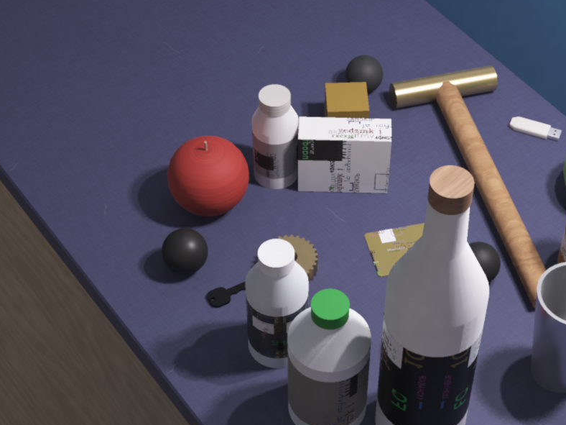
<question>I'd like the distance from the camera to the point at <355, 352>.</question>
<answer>About 99.7 cm.</answer>
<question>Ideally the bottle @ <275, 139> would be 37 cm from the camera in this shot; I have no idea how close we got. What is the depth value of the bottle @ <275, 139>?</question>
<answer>About 120.4 cm.</answer>
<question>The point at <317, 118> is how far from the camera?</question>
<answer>About 121.6 cm.</answer>
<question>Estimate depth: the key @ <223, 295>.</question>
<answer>About 116.7 cm.</answer>
